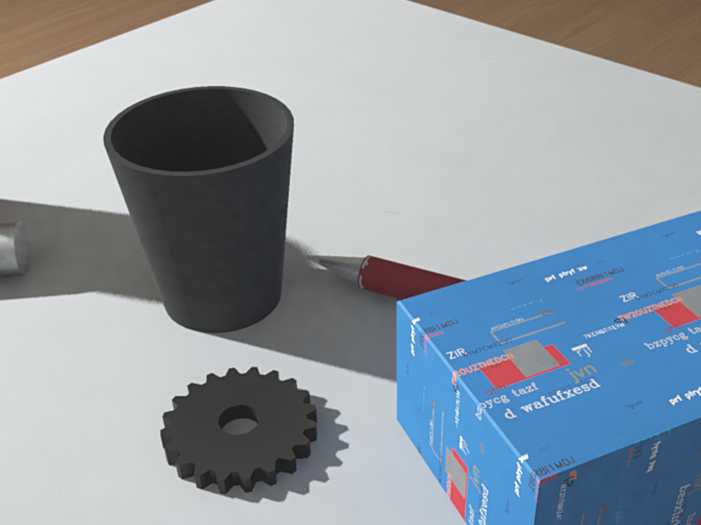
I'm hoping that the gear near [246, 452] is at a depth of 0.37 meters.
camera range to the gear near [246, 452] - 0.35 meters.
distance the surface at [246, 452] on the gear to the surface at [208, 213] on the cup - 0.1 meters.
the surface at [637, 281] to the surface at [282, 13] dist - 0.47 meters.
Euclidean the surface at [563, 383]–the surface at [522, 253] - 0.17 meters.
